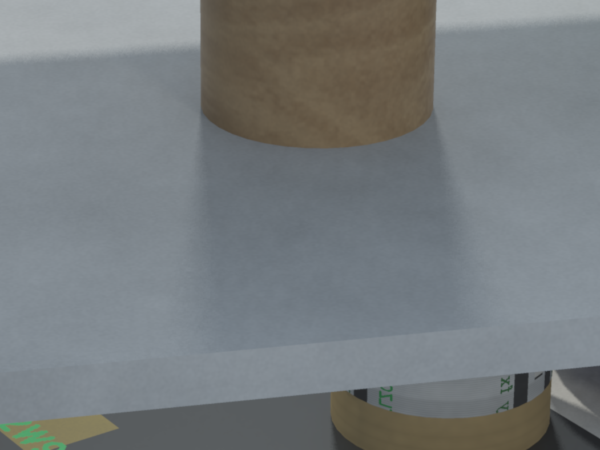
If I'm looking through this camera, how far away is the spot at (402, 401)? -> about 75 centimetres
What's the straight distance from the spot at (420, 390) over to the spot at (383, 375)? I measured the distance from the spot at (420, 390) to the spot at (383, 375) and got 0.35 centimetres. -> That 0.35 centimetres doesn't fit this picture. I'd estimate 28 centimetres.
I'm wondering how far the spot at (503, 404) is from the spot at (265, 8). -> about 25 centimetres
